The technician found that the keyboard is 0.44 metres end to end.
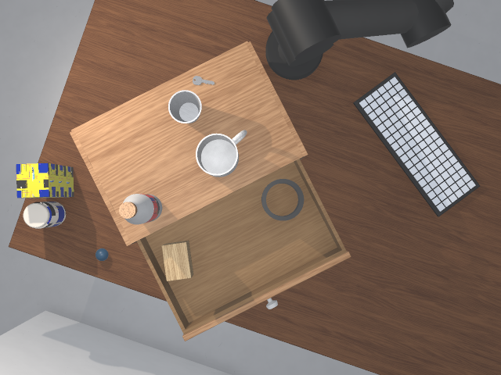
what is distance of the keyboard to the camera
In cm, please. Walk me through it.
Actual span = 44.0 cm (given)
Edges: (374, 88), (459, 201)
Span in the image = √((459 - 374)² + (201 - 88)²) = 141 px
Focal length ≈ 620 px
Distance = focal length × actual span / span in the image = 620 × 44.0 / 141 = 193.5 cm
